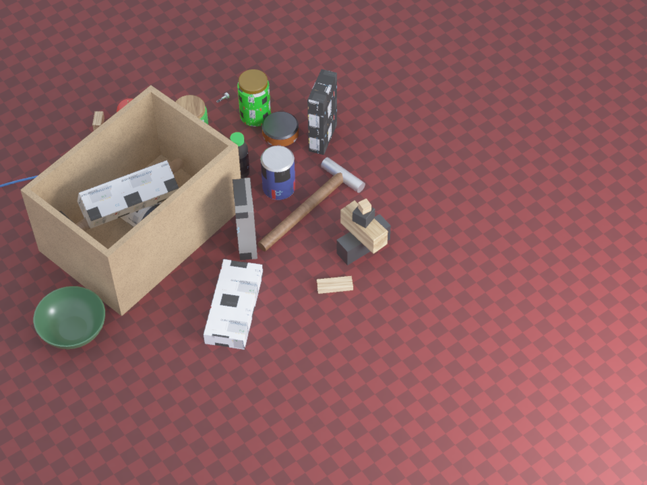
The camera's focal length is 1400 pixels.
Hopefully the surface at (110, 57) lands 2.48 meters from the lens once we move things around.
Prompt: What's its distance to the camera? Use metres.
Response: 3.41 meters

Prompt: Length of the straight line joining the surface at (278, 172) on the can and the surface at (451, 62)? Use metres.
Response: 0.59 meters

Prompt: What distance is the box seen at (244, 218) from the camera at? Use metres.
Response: 2.94 meters

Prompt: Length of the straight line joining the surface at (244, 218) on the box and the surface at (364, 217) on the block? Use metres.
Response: 0.25 meters

